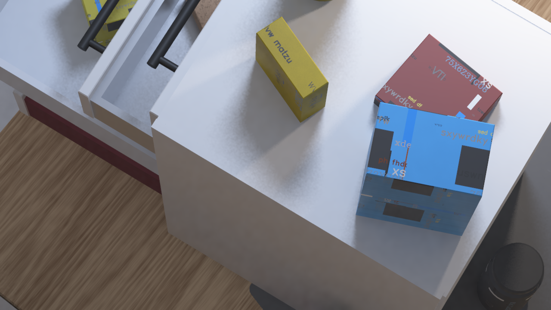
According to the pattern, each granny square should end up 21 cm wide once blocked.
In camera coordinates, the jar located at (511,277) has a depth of 234 cm.
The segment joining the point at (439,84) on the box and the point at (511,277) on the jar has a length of 41 cm.
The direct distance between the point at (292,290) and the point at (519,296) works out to 25 cm.
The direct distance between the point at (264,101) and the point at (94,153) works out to 43 cm.
